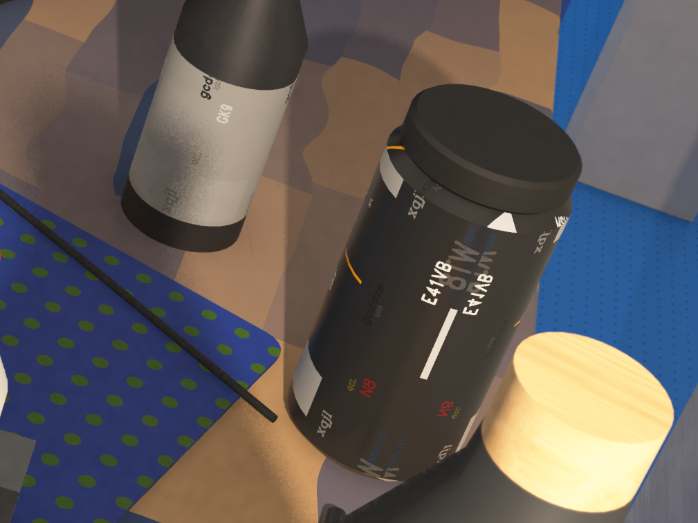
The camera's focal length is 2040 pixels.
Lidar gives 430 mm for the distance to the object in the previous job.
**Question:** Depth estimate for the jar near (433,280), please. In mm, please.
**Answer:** 774 mm.

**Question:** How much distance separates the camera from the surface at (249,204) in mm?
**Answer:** 933 mm.

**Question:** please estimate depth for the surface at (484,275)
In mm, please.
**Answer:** 772 mm.

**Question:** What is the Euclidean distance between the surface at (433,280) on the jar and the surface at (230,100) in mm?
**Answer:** 156 mm.

